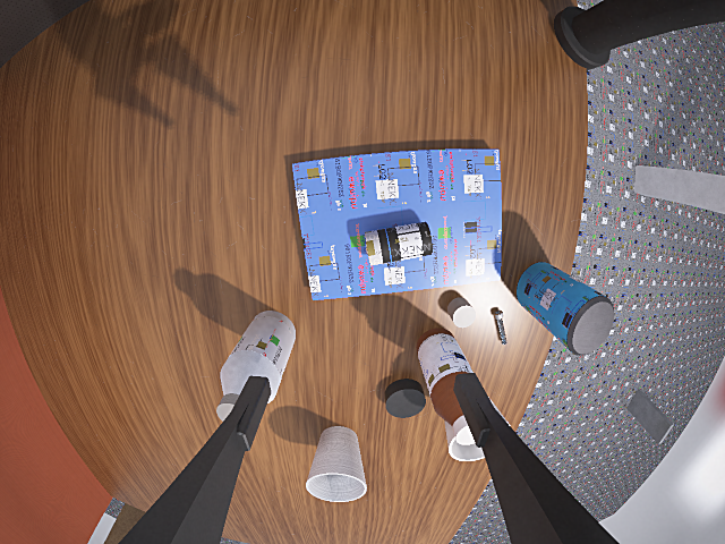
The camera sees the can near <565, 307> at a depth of 24.5 centimeters.
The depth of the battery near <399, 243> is 27.4 centimeters.
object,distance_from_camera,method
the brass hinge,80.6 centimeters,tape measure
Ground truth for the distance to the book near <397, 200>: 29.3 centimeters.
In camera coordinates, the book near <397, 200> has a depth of 29.3 centimeters.
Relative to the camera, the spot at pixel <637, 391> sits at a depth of 155.4 centimeters.
